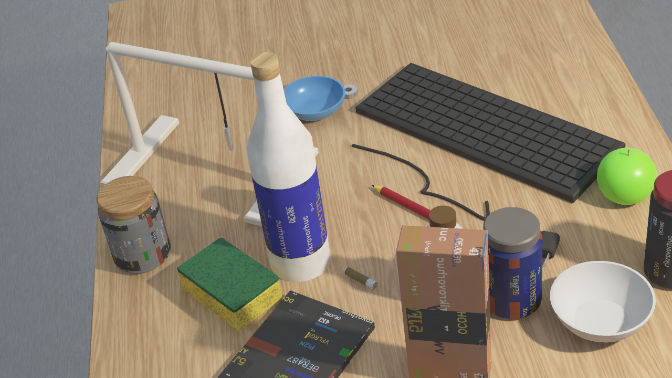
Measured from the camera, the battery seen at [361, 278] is 135 centimeters away.
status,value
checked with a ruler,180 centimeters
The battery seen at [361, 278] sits 180 centimeters from the camera.
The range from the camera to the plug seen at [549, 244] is 179.8 centimeters.
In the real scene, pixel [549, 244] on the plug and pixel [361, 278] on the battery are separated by 30.6 centimeters, point to point.
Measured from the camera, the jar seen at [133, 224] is 180.6 centimeters away.
